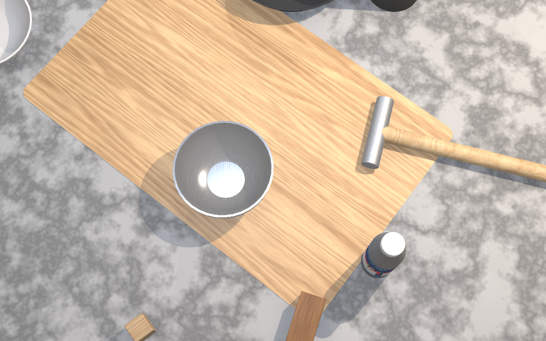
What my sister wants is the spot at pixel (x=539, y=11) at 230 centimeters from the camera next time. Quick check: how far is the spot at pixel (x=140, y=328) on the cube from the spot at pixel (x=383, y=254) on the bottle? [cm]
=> Approx. 35 cm
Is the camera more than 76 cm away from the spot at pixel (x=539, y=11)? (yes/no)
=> Yes
